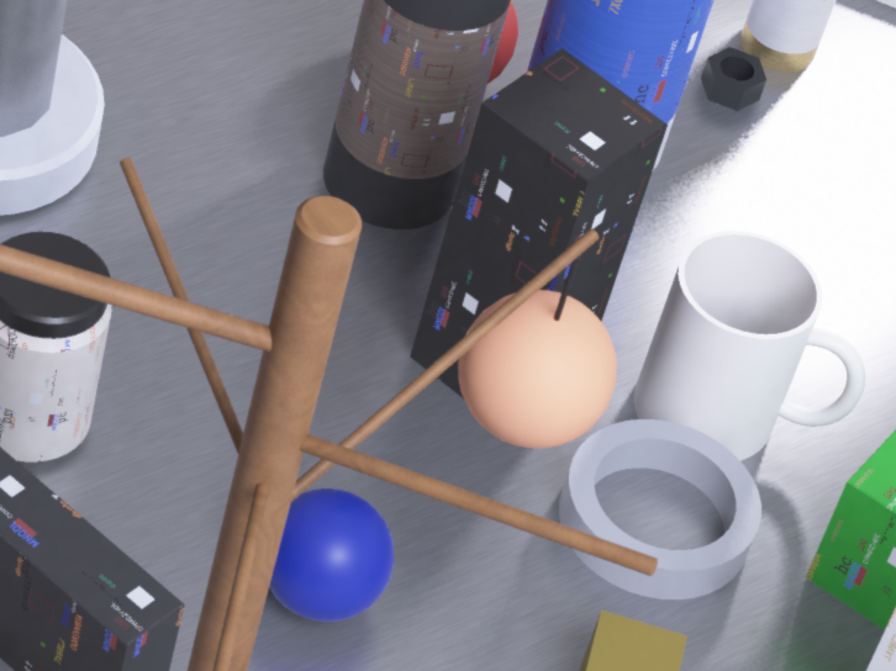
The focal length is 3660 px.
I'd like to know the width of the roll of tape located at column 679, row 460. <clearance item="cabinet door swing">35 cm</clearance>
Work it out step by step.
Depth ~ 189.9 cm
Edges: (567, 478), (753, 540)
Size in pixels = sqrt((753 - 567)**2 + (540 - 478)**2) = 196 px
Physical size = depth * size in pixels / focal length = 189.9 * 196 / 3660 = 10.2 cm
